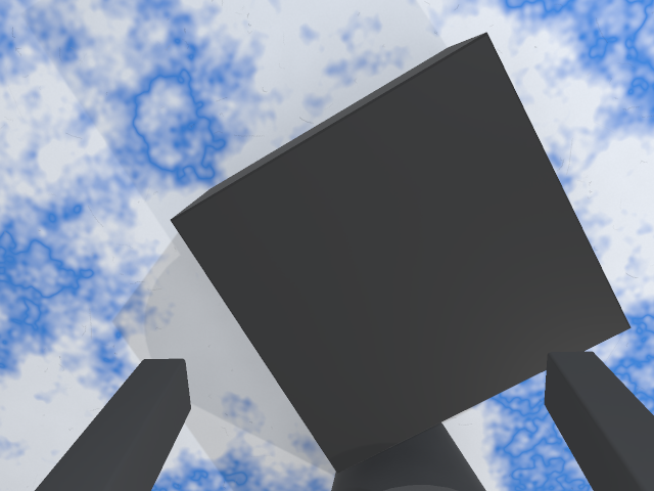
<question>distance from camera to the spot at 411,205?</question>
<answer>Approximately 7.5 inches.</answer>
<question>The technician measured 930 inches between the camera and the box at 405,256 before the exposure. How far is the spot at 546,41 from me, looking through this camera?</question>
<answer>It's about 9.4 inches away.</answer>
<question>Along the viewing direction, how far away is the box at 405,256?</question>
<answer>930 inches can't be right. It looks like about 7.7 inches.</answer>
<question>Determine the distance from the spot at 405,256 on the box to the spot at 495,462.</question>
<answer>About 5.9 inches apart.</answer>
